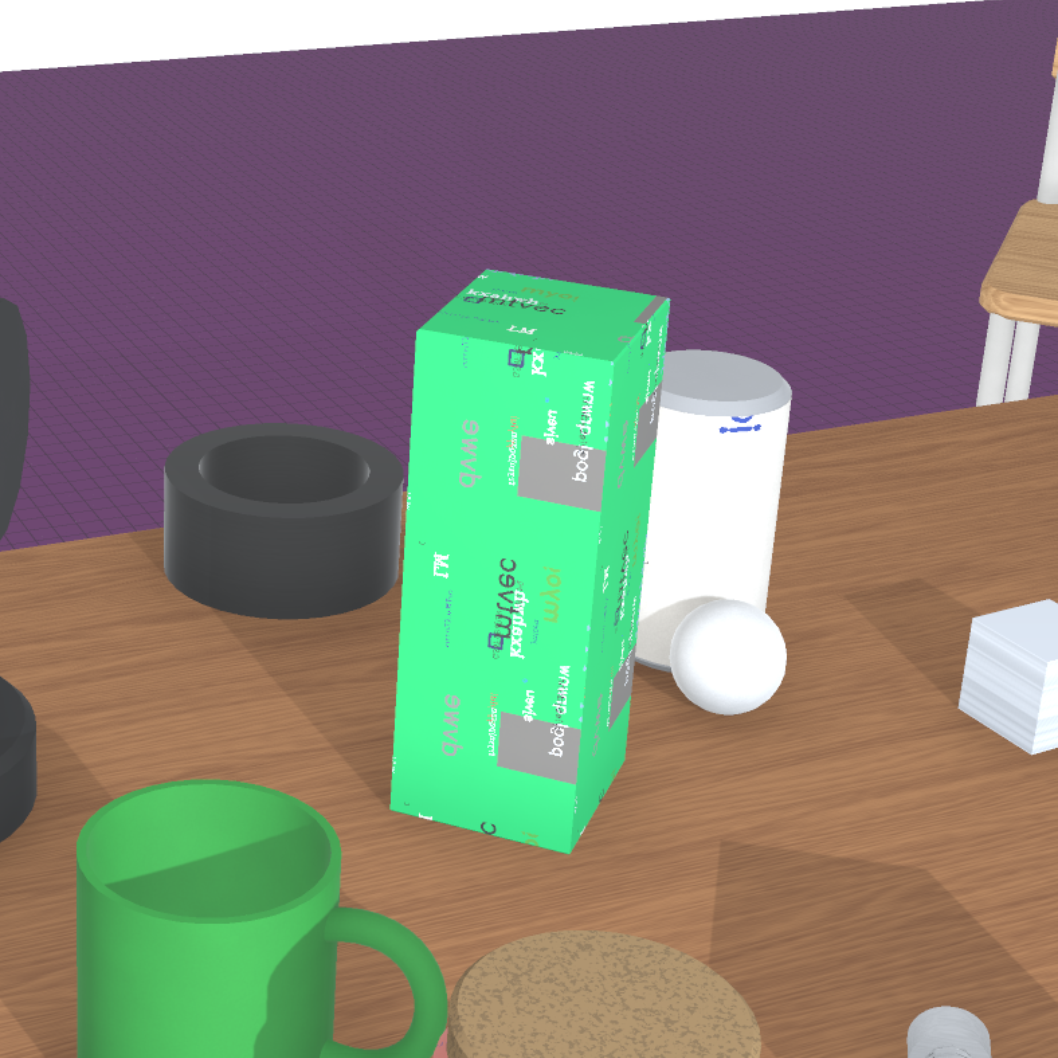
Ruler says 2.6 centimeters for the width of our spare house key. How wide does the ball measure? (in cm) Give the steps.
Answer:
Distance ≈ 93.0 cm
Endpoints: (670, 656), (786, 656)
Apparent size = 786 − 670 = 116 px
Focal length ≈ 2360 px
Physical size = distance × apparent size / focal length = 93.0 × 116 / 2360 = 4.6 cm
